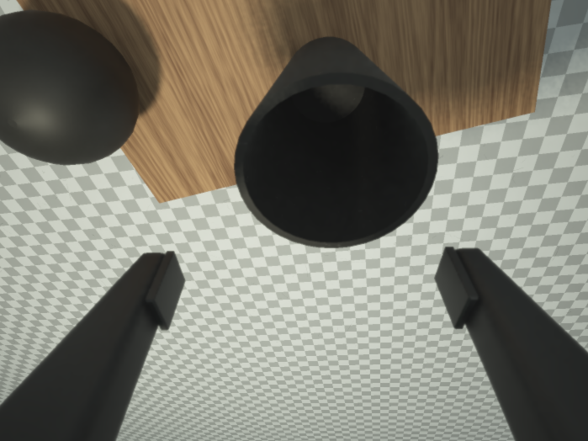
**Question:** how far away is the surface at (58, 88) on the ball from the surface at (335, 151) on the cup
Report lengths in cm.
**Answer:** Around 12.1 cm.

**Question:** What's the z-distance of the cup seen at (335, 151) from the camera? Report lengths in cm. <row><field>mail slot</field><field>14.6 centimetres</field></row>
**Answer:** Around 16.9 cm.

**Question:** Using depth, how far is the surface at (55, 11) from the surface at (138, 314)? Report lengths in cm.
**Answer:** Around 17.3 cm.

